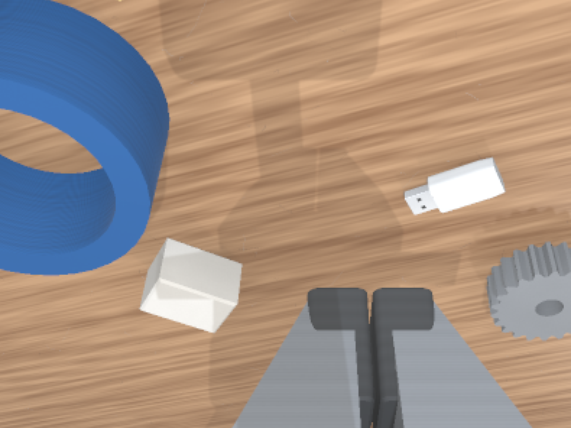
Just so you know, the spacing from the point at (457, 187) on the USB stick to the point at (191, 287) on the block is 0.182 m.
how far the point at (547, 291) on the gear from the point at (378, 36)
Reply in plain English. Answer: Taking depth into account, the point at (547, 291) on the gear and the point at (378, 36) are 0.217 m apart.
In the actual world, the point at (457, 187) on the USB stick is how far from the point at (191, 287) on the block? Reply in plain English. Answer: The segment joining the point at (457, 187) on the USB stick and the point at (191, 287) on the block has a length of 0.182 m.
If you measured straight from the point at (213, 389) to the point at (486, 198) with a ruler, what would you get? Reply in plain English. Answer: Taking depth into account, the point at (213, 389) and the point at (486, 198) are 0.317 m apart.
